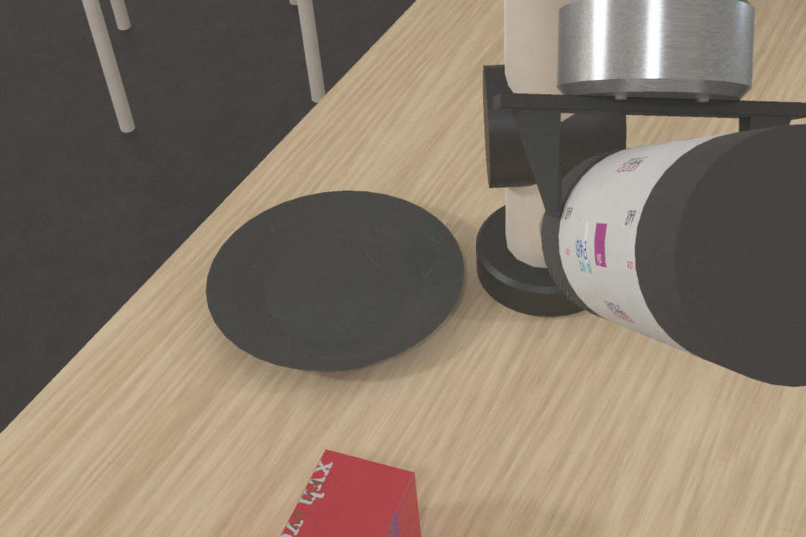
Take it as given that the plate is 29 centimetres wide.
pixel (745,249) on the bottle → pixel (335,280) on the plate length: 92.2 centimetres.
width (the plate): 29 centimetres.
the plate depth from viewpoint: 133.1 centimetres.
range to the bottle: 44.4 centimetres.
